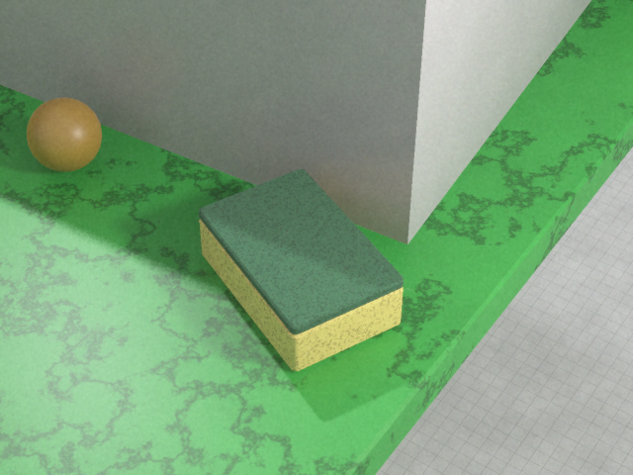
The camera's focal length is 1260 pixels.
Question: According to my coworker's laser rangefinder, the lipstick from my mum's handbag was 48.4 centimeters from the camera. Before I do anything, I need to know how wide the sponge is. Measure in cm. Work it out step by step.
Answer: Distance ≈ 65.4 cm
Opposite edges: (244, 308), (353, 224)
Apparent size = √((353 − 244)² + (308 − 224)²) = 138 px
Actual size = distance × apparent size / focal length = 65.4 × 138 / 1260 = 7.2 cm
